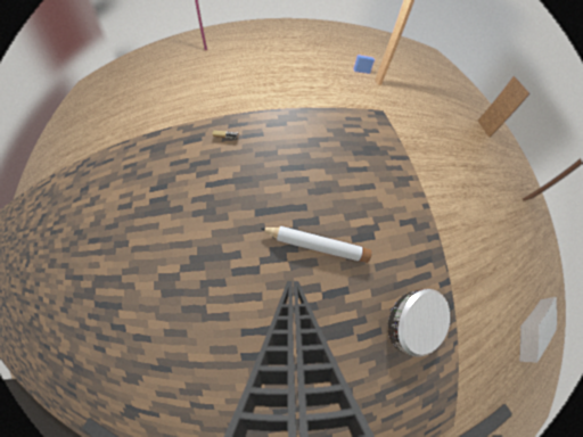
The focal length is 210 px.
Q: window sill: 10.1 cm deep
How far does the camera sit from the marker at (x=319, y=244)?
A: Roughly 23 cm
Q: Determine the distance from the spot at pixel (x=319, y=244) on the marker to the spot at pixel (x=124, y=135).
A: Roughly 210 cm
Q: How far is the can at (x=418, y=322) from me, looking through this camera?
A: Roughly 18.2 cm
